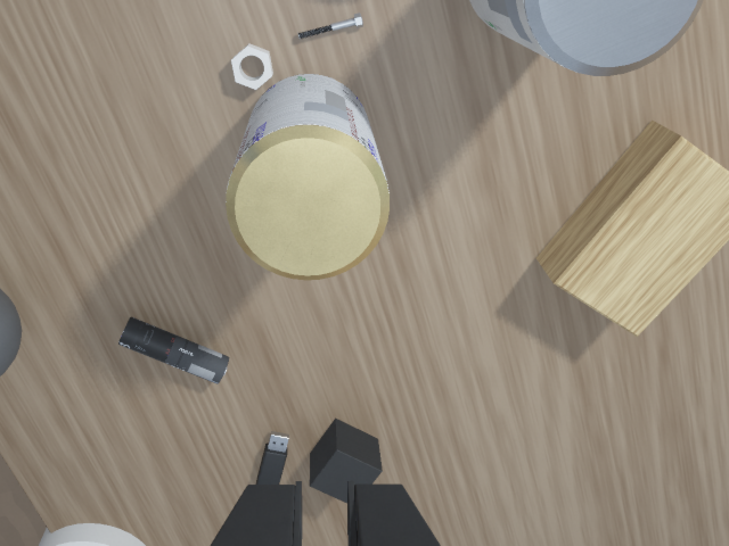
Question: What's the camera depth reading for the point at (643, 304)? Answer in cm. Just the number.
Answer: 41.7

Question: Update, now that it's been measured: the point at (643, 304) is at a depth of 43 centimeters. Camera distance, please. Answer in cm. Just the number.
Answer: 43

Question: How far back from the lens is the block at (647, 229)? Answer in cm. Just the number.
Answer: 41

